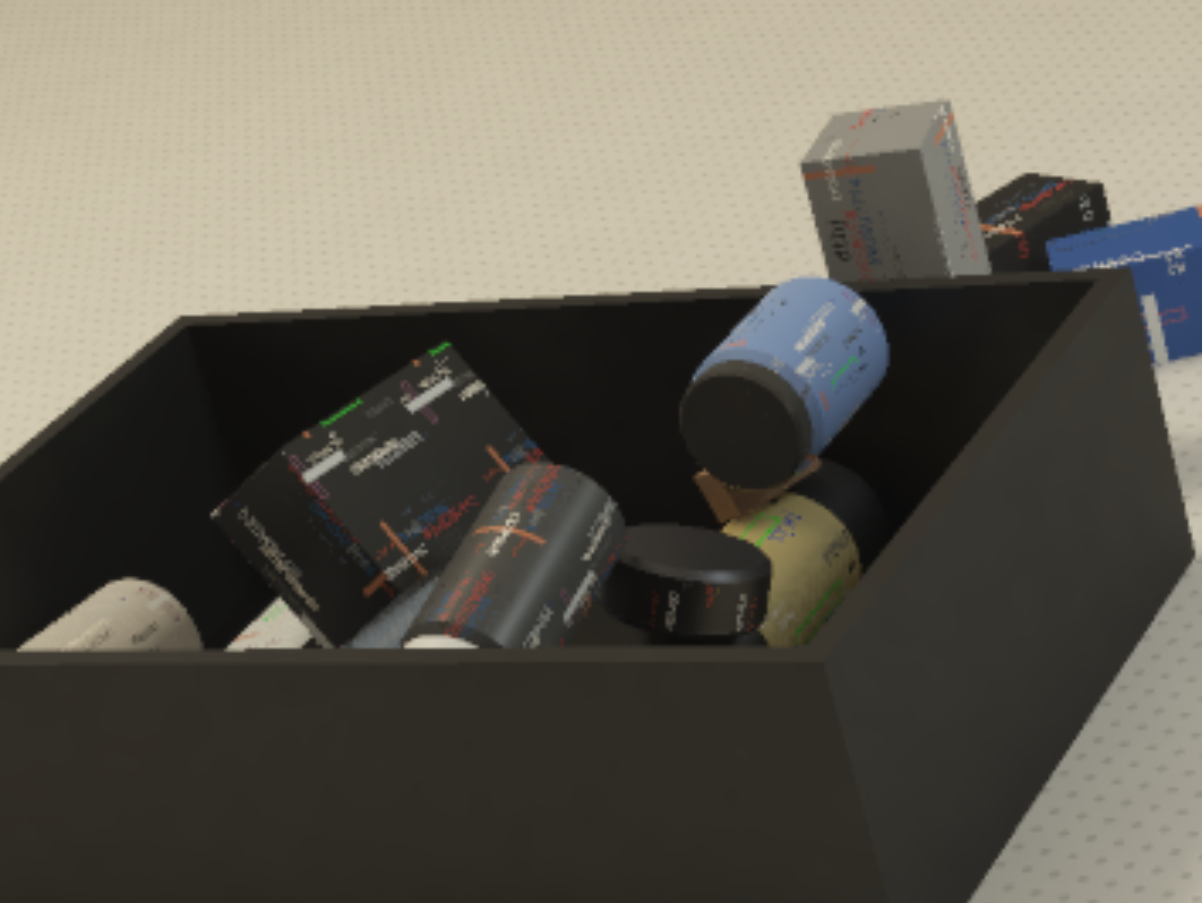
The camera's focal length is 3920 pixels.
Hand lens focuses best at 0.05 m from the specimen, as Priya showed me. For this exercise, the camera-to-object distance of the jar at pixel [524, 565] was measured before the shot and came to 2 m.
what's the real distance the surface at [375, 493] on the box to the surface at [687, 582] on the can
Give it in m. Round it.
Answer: 0.2 m
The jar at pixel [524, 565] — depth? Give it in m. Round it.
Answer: 2 m
